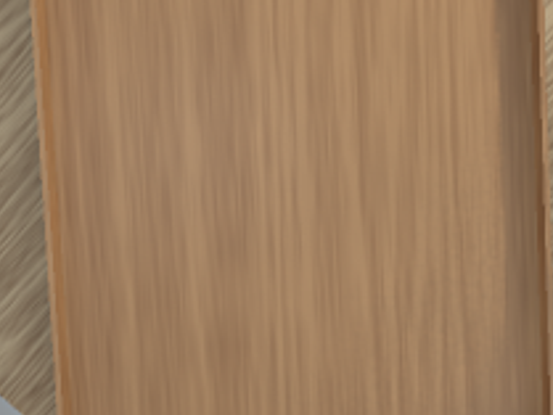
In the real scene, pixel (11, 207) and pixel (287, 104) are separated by 4.8 in, point to point.
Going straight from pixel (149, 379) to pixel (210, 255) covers 2.3 in.
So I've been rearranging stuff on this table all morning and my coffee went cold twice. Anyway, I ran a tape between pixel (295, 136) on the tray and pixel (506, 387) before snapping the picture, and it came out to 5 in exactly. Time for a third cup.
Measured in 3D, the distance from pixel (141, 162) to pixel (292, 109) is 2.4 in.
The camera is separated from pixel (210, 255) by 13.3 in.
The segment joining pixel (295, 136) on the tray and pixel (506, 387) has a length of 5 in.
